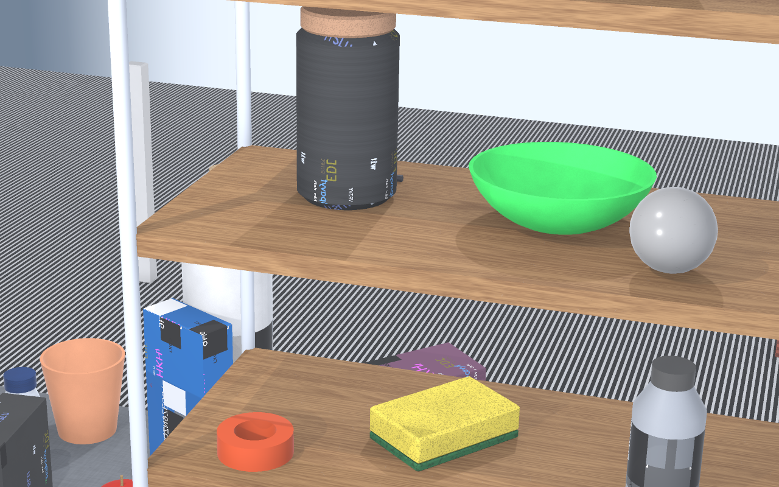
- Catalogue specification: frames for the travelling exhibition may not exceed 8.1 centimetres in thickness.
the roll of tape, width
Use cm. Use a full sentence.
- Measured across, the roll of tape comes to 5.7 centimeters.
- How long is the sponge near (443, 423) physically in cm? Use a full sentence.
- Along its longest axis, the sponge near (443, 423) measures 10.8 centimeters.
